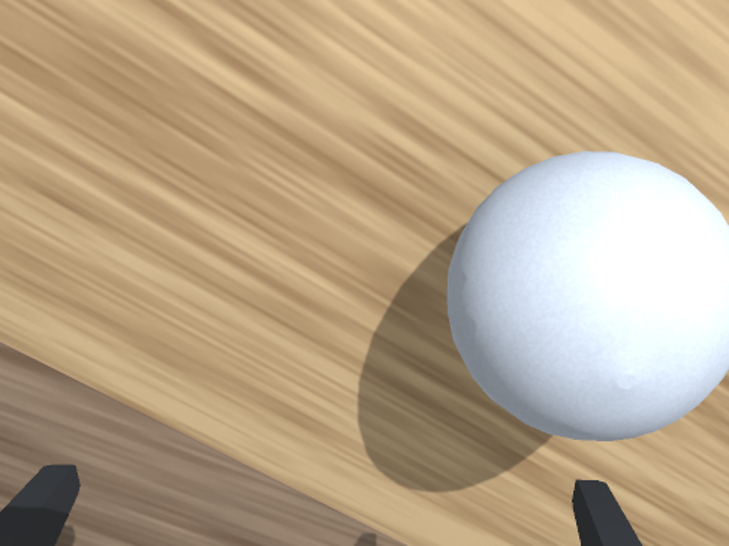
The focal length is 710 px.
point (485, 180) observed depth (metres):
0.16
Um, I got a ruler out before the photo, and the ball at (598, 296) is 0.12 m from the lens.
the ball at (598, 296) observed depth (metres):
0.12
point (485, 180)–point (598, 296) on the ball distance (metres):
0.058
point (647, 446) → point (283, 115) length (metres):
0.14
